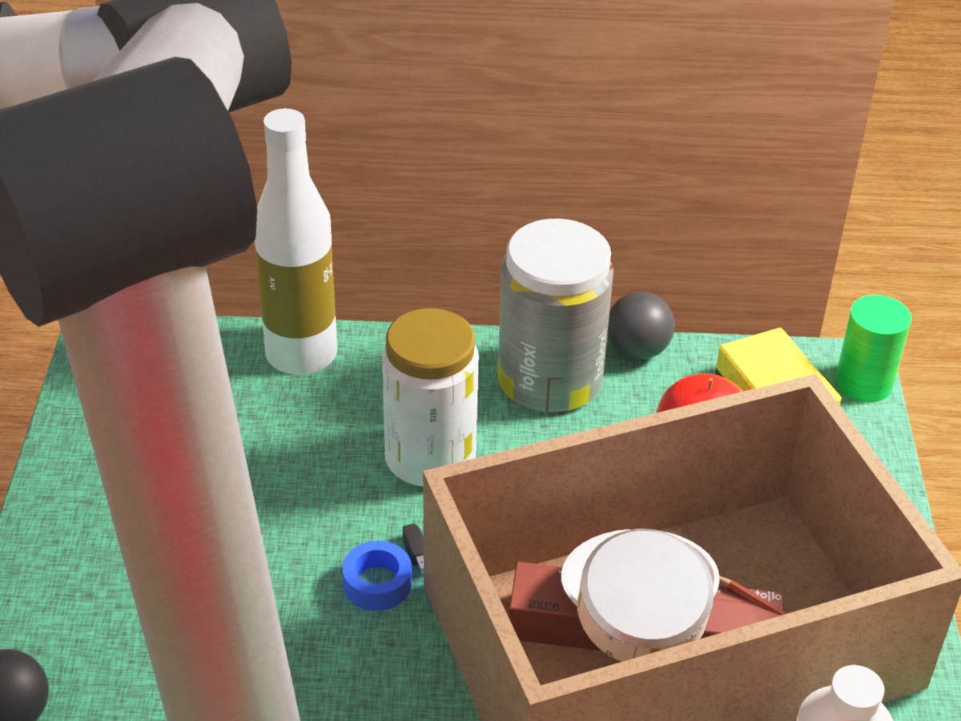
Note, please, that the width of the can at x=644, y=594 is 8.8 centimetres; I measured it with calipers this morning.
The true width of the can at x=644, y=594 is 8.8 centimetres.
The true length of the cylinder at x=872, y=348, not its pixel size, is 8.8 centimetres.
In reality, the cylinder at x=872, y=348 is 4.7 centimetres wide.
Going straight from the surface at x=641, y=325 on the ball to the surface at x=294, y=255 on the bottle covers 28.9 centimetres.
